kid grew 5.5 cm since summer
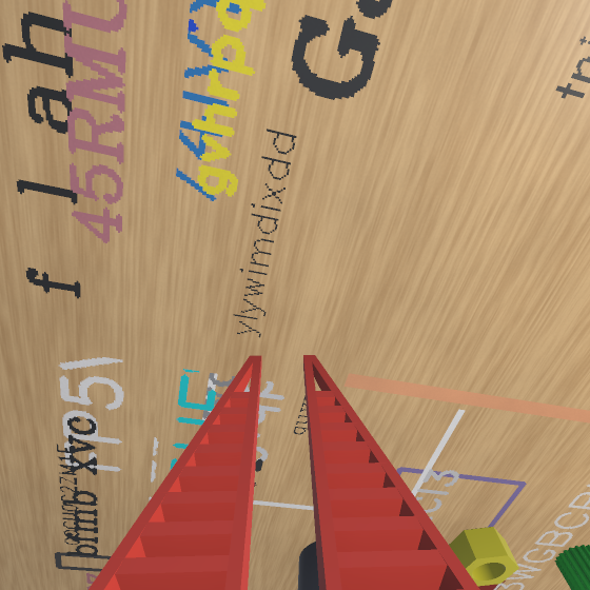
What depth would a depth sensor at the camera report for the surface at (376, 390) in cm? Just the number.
18.1
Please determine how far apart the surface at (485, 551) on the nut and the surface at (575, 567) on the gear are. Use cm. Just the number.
7.4
